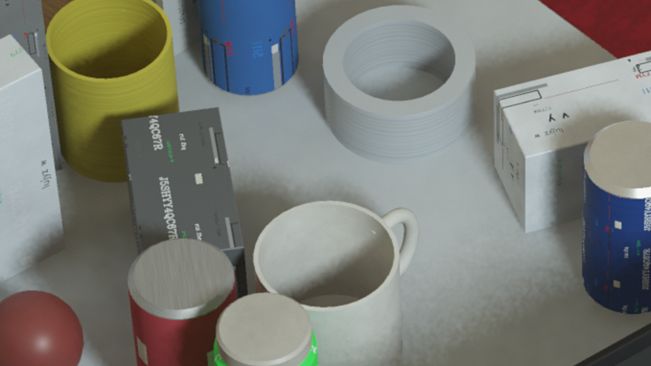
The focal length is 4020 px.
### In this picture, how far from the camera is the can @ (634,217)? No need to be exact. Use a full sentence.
The distance from the camera to the can @ (634,217) is 2.5 m.

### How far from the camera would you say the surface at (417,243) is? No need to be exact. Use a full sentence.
Relative to the camera, the surface at (417,243) sits at a depth of 2.6 m.

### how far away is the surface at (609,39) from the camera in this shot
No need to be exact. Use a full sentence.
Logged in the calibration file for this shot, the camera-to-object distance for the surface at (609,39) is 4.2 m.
The distance between the lens and the surface at (609,39) is 4.2 m.

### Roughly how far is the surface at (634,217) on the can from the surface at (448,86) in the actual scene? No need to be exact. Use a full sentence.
A straight line from the surface at (634,217) on the can to the surface at (448,86) would be 0.2 m long.

